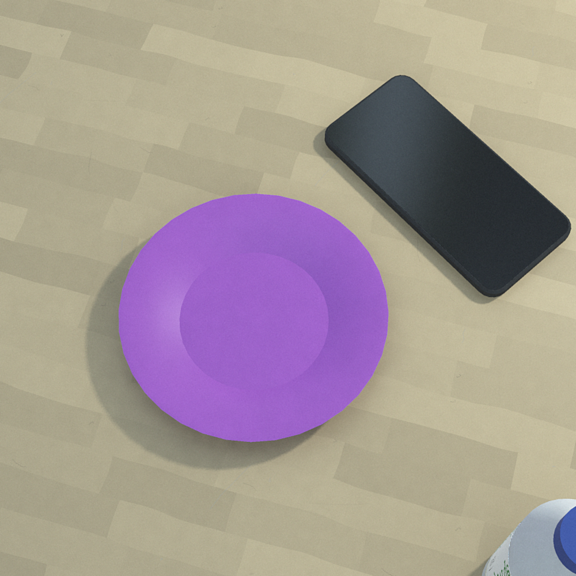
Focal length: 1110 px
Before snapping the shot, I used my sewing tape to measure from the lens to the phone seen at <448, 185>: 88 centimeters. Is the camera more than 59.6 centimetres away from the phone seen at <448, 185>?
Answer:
yes
